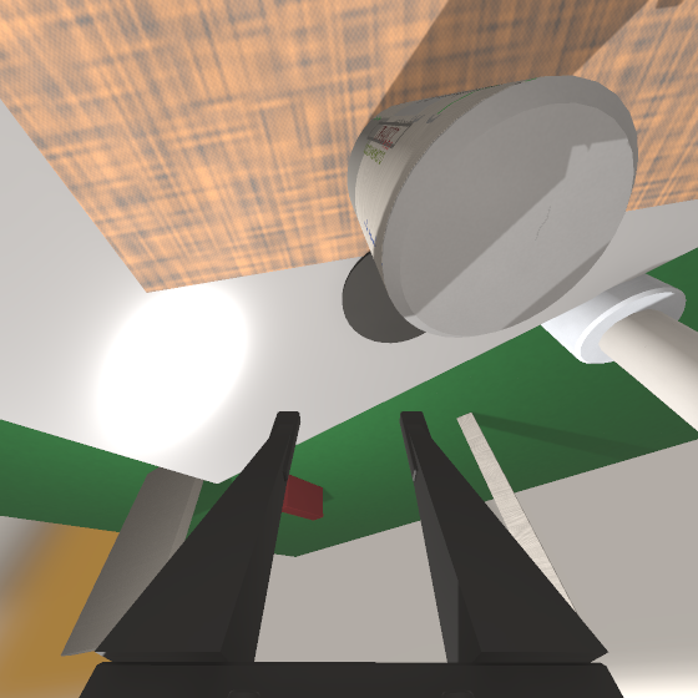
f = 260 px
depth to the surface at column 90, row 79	12.2 centimetres.
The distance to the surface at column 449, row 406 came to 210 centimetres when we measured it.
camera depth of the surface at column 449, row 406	210 centimetres.
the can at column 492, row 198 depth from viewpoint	6.3 centimetres.
